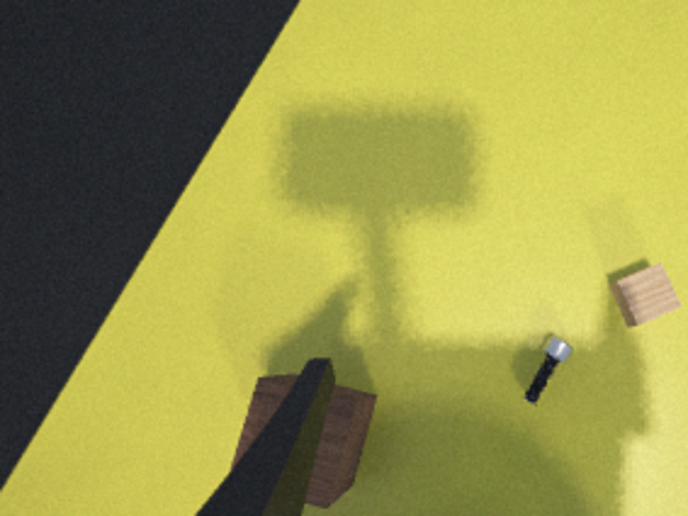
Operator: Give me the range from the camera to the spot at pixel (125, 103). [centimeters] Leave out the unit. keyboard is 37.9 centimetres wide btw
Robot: 144.4
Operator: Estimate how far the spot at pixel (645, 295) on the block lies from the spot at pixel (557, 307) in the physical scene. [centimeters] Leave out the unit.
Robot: 4.2
